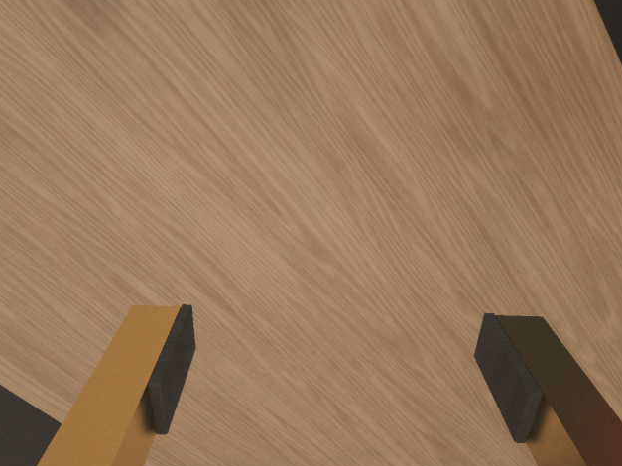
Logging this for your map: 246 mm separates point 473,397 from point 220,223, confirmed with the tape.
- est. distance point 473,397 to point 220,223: 246 mm
